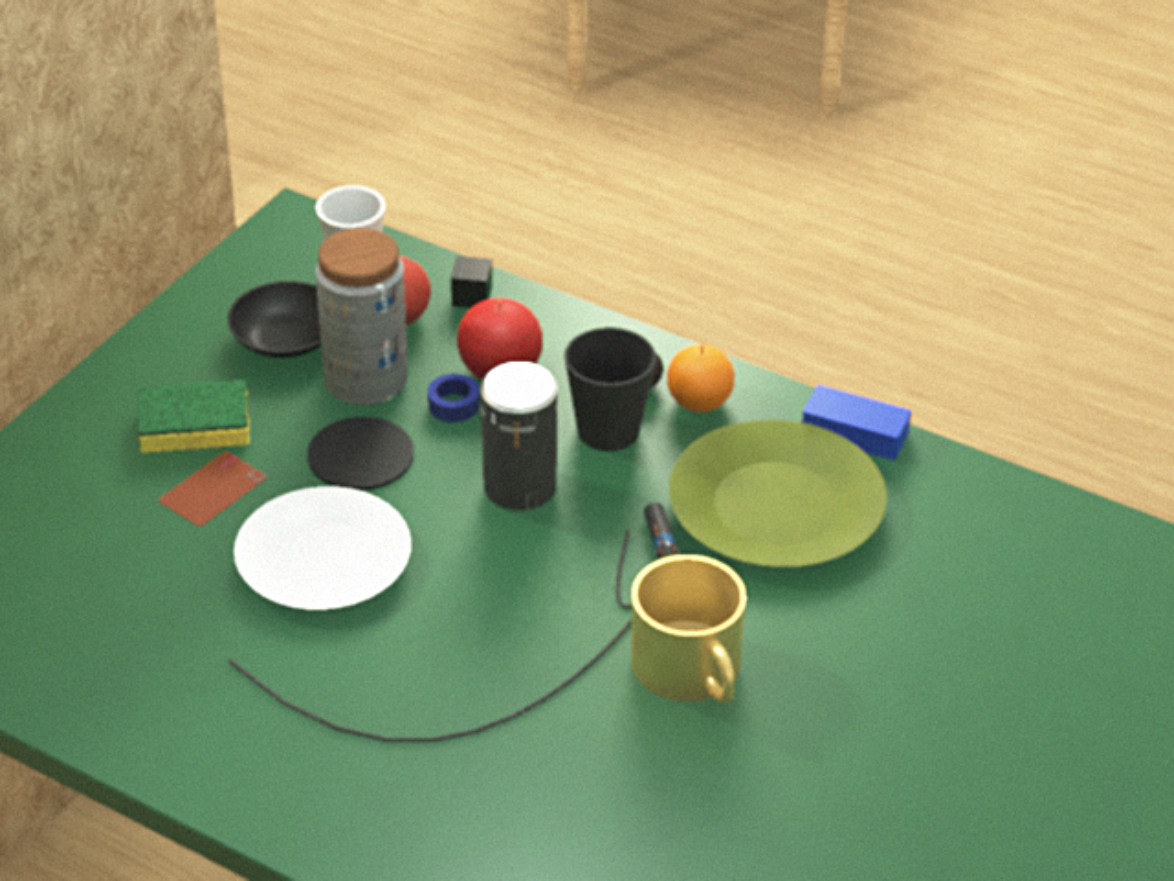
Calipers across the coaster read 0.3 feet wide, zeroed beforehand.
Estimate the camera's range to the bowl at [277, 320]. 7.8 feet.
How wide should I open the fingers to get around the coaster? 0.3 feet.
